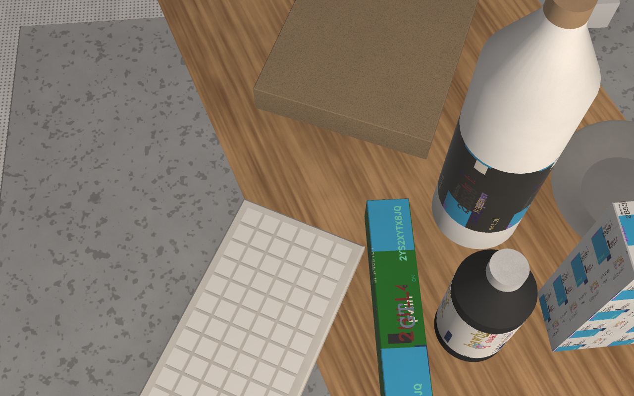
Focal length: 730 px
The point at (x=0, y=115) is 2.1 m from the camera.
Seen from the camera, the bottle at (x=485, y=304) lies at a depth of 0.677 m.
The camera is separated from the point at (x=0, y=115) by 2.1 m.
